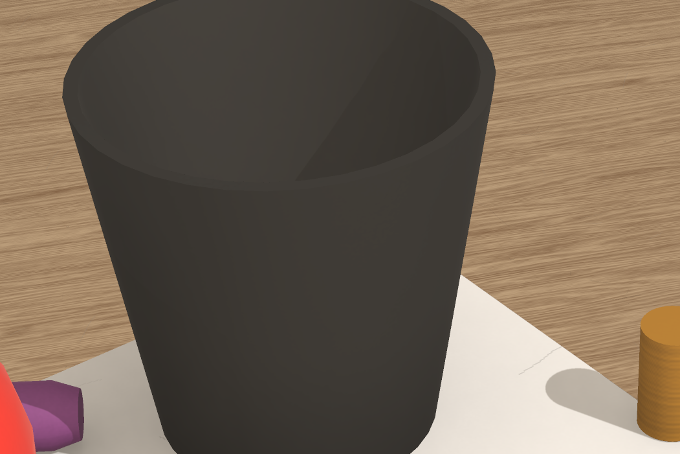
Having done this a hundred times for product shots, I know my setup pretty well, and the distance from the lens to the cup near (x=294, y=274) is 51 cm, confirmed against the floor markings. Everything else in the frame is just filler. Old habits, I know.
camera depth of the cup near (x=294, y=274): 51 cm
